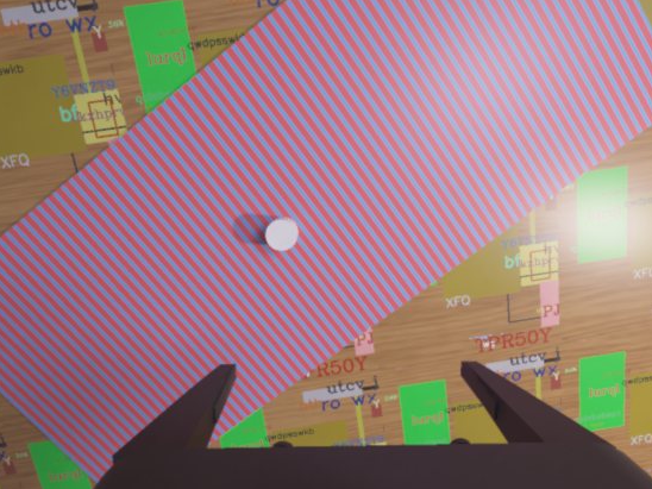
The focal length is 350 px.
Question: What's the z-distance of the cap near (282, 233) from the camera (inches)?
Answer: 10.3 inches

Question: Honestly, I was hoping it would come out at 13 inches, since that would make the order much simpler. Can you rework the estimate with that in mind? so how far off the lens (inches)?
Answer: 10.3 inches

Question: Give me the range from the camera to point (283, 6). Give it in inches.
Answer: 9.9 inches

